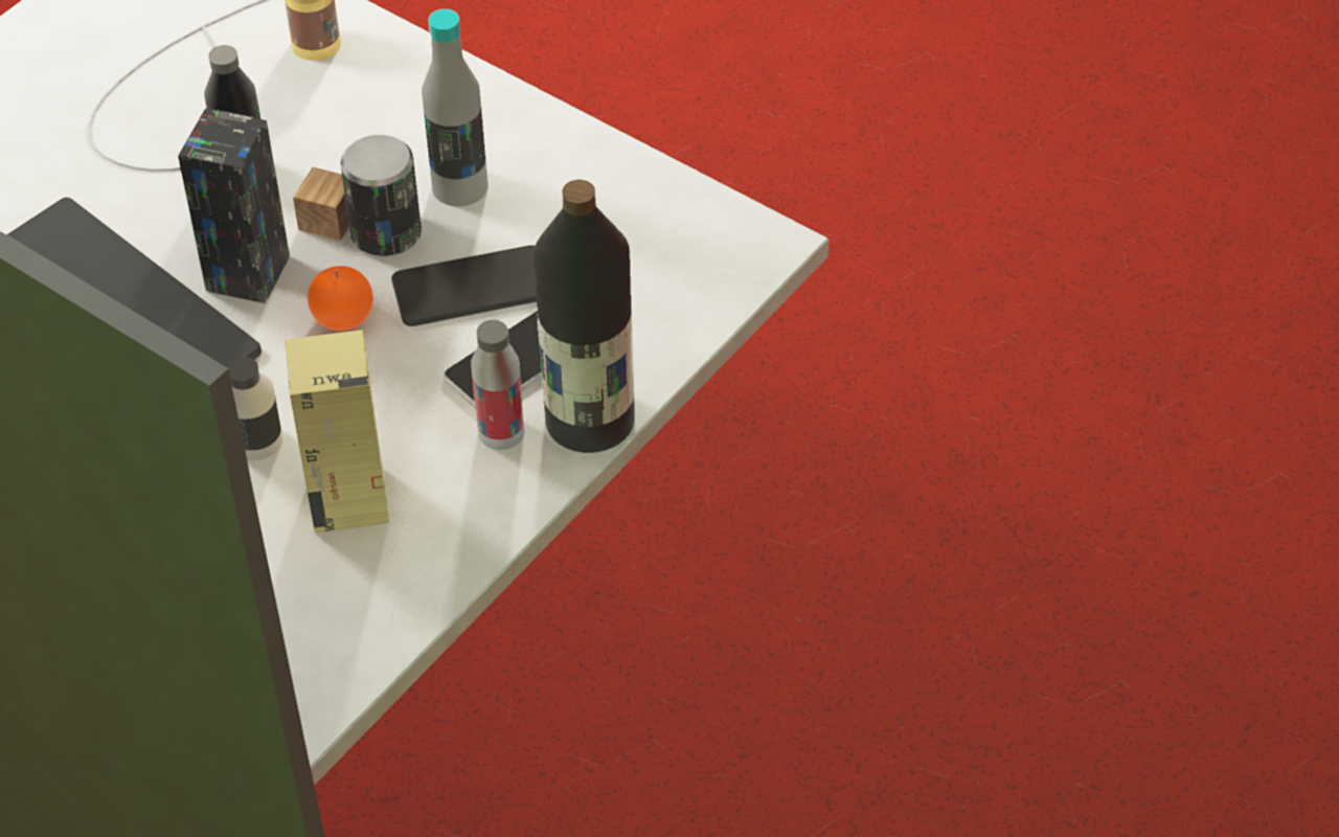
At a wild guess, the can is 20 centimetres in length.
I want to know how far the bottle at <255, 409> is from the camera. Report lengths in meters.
approximately 2.49 meters
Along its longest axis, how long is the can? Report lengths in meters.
approximately 0.12 meters
